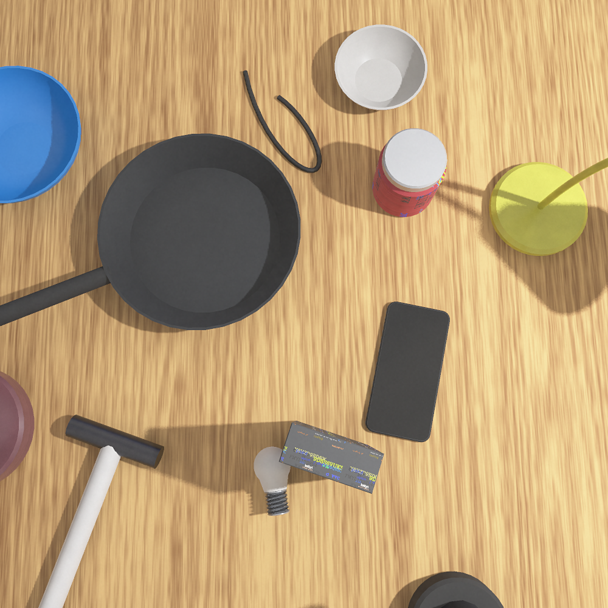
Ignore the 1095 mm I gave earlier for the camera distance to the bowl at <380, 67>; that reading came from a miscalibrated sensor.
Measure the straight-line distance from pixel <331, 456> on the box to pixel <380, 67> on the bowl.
About 515 mm apart.
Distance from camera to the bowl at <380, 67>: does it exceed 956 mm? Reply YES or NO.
NO
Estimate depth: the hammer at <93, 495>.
712 mm or so.
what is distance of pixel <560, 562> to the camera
Pixel <560, 562> sits about 718 mm away.
